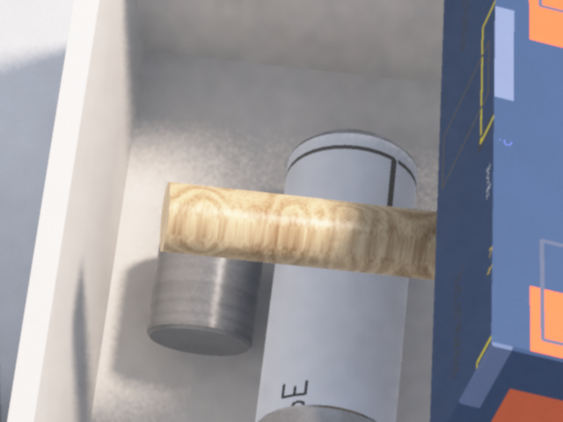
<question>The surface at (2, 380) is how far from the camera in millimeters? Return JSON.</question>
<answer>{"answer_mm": 963}</answer>
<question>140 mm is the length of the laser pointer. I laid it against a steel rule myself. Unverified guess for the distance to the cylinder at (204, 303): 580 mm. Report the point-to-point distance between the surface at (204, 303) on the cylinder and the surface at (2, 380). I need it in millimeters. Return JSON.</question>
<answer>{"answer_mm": 98}</answer>
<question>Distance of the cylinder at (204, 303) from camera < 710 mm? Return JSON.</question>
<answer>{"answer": false}</answer>
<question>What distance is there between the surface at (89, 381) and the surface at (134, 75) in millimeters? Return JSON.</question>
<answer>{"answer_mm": 130}</answer>
